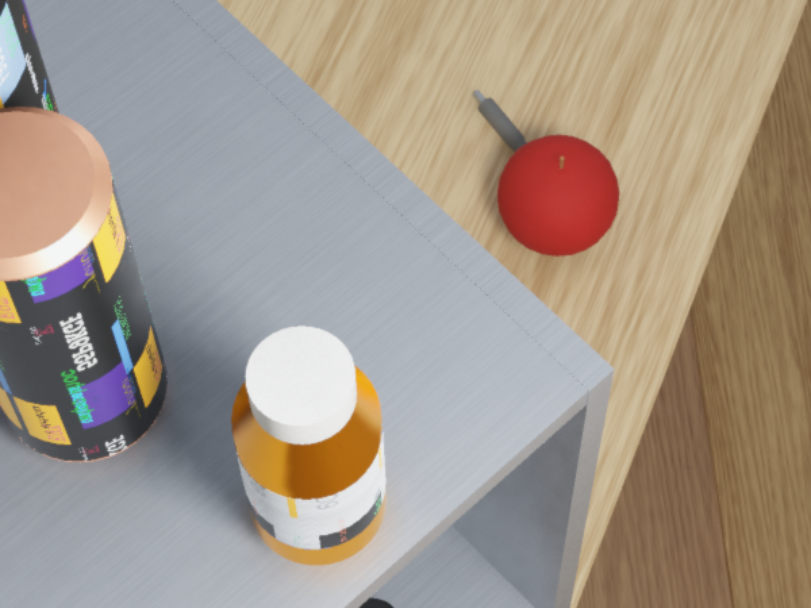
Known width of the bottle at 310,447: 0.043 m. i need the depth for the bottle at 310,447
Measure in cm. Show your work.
Physical span ≈ 4.3 cm (from the question)
Edges: (236, 452), (383, 439)
Span in the image = √((383 − 236)² + (452 − 439)²) = 148 px
Focal length ≈ 2050 px
Distance = focal length × physical span ÷ span in the image = 2050 × 4.3 ÷ 148 = 59.6 cm
